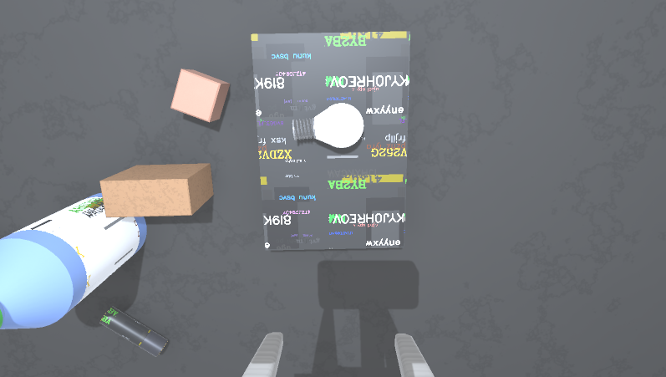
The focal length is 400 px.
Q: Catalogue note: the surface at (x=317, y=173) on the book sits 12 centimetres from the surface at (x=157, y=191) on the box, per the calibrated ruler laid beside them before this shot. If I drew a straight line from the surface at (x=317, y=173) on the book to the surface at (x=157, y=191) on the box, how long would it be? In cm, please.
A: 12 centimetres.
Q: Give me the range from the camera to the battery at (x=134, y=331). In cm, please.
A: About 37.1 centimetres.
